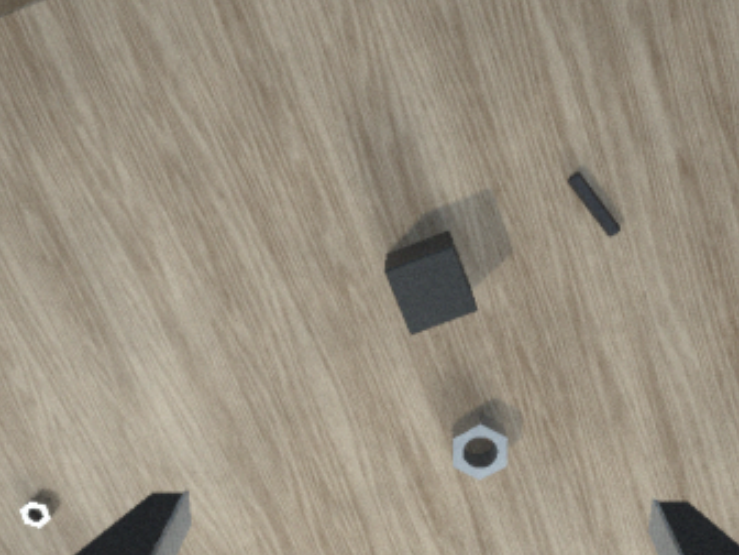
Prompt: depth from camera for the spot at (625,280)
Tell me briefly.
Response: 42.4 cm.

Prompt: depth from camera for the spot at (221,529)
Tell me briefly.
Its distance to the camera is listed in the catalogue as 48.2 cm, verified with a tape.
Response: The depth is 48.2 cm.

